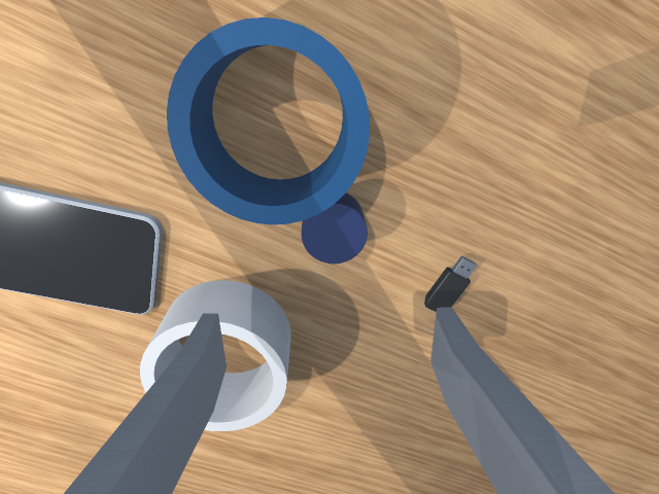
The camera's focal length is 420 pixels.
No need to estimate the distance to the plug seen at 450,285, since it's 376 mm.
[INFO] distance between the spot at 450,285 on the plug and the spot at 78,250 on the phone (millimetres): 323
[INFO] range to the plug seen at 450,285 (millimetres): 376
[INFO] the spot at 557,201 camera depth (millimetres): 354
